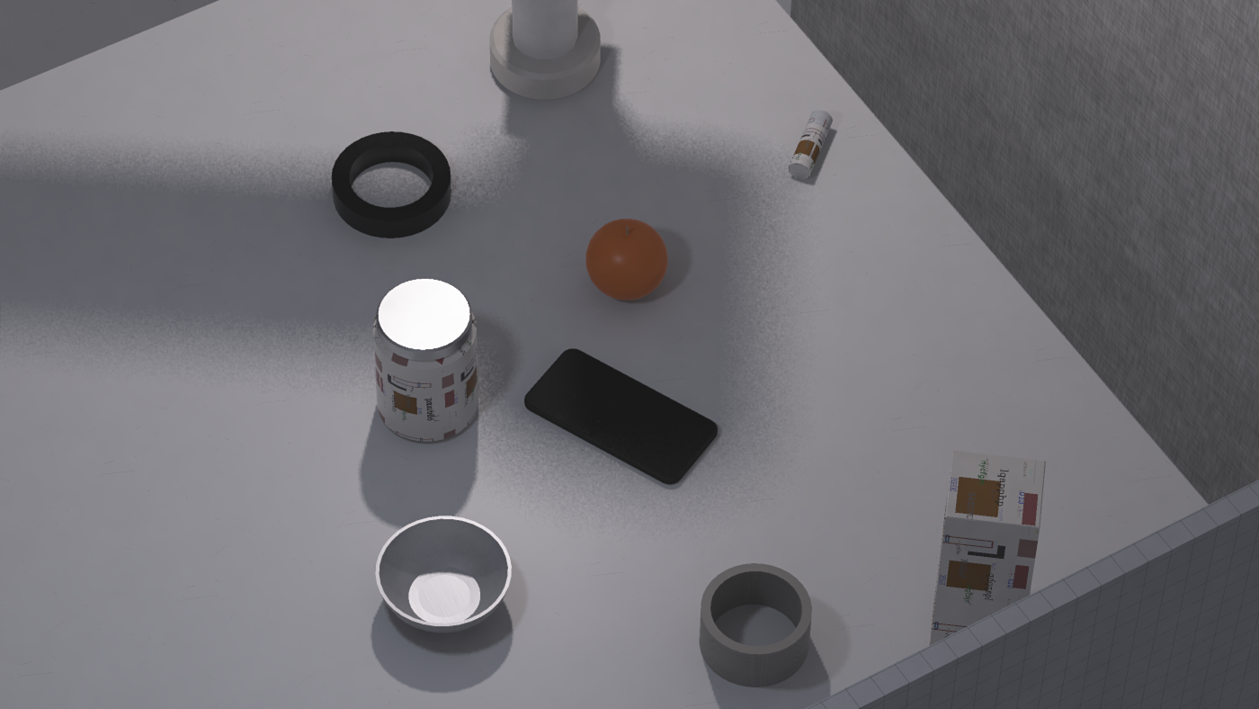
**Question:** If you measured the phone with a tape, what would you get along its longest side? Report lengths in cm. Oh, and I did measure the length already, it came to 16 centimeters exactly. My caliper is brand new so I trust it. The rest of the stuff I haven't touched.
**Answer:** Using the given value, 16 centimeters.

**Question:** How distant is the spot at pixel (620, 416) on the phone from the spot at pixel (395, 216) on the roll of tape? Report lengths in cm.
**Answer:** Straight line: 29 centimeters.

